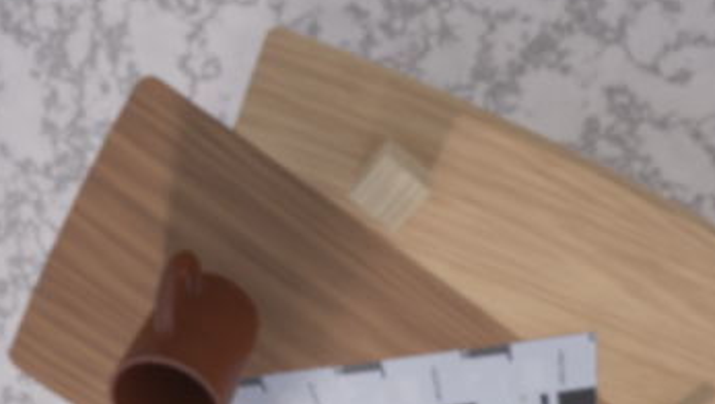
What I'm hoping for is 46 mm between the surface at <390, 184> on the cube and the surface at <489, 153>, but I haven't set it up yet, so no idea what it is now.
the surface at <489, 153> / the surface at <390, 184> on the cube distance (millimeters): 62
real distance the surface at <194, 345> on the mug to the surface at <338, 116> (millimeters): 147
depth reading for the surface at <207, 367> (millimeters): 336
